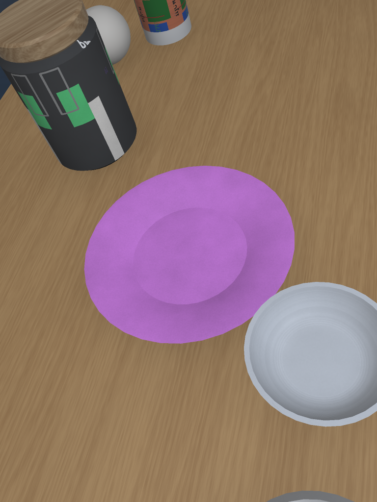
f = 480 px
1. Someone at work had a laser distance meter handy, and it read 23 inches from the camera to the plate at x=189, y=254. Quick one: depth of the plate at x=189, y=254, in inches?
23
